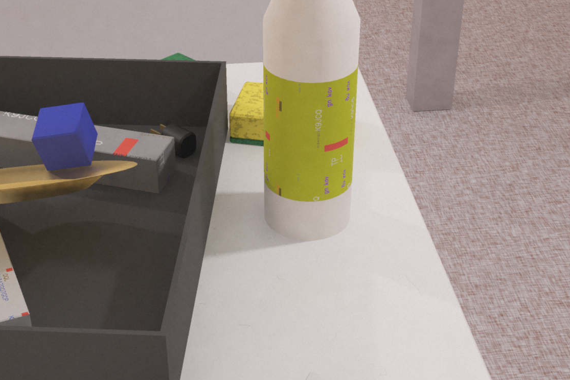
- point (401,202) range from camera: 88 cm
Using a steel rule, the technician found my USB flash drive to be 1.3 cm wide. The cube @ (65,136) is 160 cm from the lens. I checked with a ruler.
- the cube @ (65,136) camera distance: 160 cm
